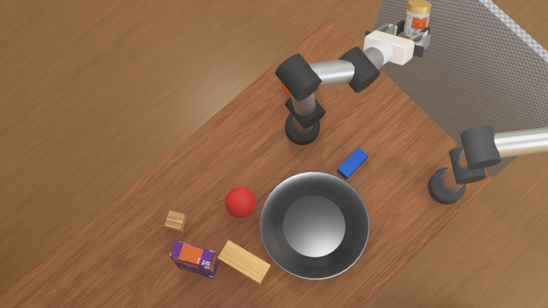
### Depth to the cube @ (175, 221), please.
approx. 1.61 m

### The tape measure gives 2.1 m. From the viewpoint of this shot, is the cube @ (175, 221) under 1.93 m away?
no

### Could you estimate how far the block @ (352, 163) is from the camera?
approx. 2.17 m

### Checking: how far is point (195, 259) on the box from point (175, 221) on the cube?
approx. 0.24 m

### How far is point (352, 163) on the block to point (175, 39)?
approx. 1.58 m

